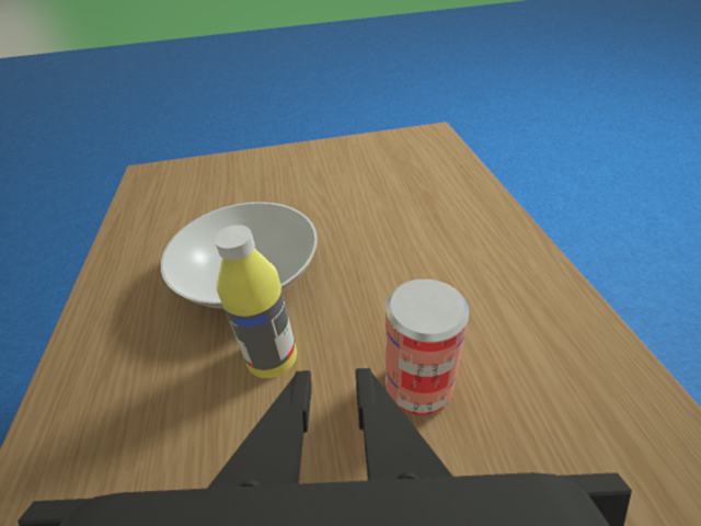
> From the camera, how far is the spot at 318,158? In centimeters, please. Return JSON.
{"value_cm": 76.9}
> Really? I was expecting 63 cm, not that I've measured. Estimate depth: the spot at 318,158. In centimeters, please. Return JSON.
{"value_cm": 76.9}
